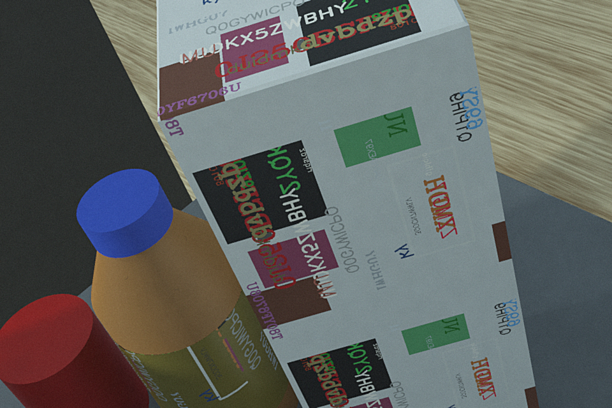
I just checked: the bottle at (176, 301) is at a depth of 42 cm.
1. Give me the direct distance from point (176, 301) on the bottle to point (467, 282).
It comes to 14.5 cm.
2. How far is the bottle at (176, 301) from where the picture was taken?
That's 42 cm.
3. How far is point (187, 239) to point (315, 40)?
Straight line: 17.1 cm.
